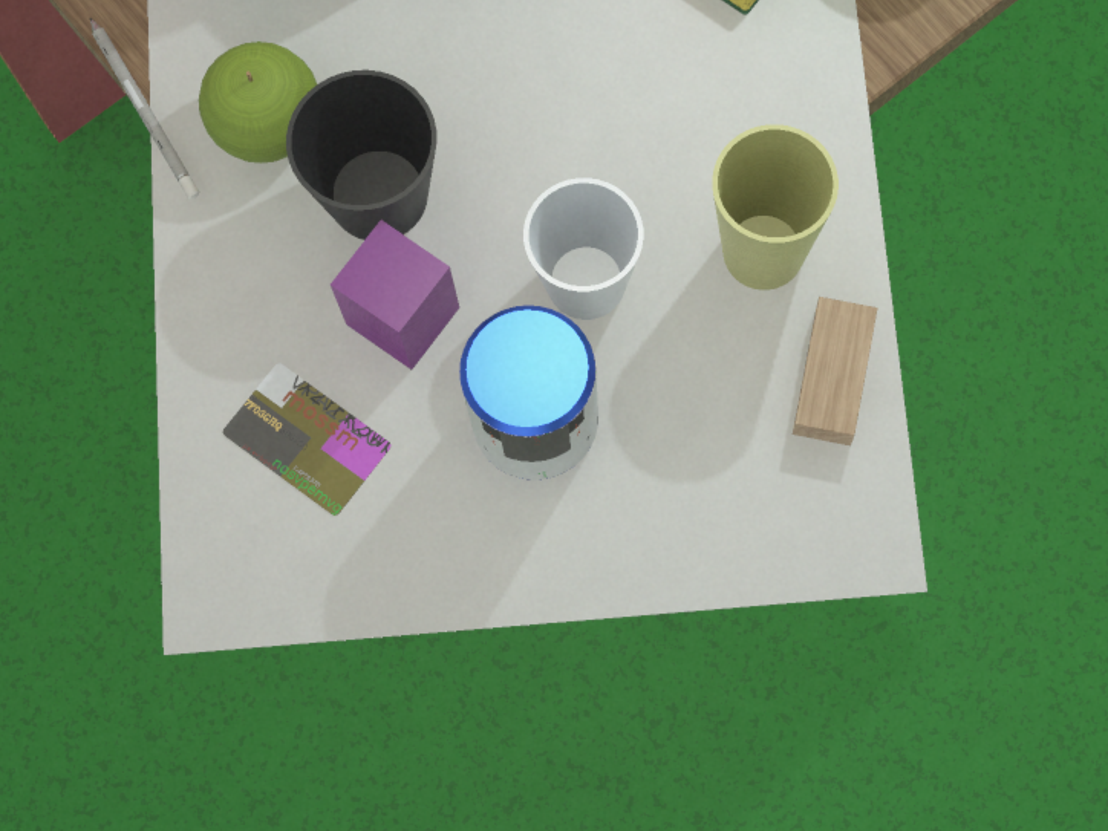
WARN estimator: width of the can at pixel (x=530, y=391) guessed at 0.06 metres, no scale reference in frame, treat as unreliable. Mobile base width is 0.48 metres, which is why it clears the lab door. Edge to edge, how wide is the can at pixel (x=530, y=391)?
Maybe 0.07 metres.
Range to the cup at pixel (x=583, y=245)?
Roughly 1.34 metres.
